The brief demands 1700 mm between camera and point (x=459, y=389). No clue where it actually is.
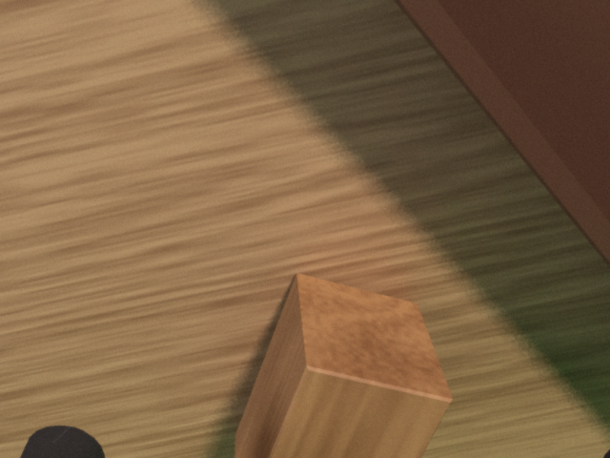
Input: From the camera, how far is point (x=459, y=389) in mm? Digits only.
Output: 168
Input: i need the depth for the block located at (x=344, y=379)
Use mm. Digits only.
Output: 123
